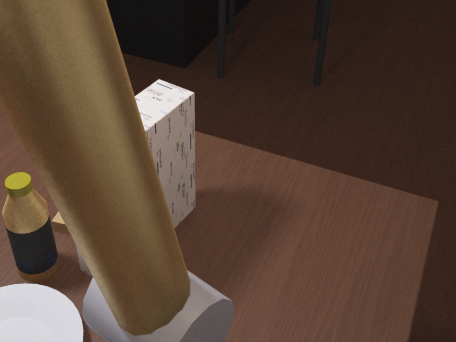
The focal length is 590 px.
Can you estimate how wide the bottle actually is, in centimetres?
5.2
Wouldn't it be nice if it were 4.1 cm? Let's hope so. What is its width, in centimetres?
5.2
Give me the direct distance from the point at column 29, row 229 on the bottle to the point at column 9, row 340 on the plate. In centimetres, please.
12.8
